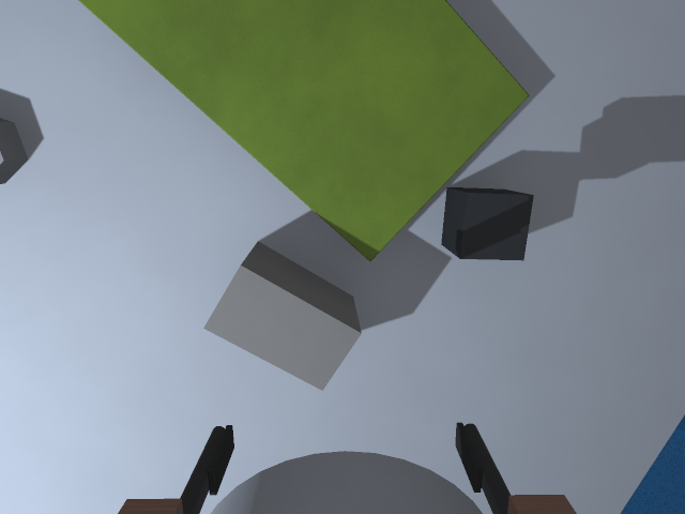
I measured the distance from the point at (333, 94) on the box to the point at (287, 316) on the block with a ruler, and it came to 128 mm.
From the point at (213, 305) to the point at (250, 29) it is 173 mm.
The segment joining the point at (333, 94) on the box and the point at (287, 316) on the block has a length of 128 mm.
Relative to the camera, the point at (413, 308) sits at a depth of 289 mm.
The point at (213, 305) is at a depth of 281 mm.
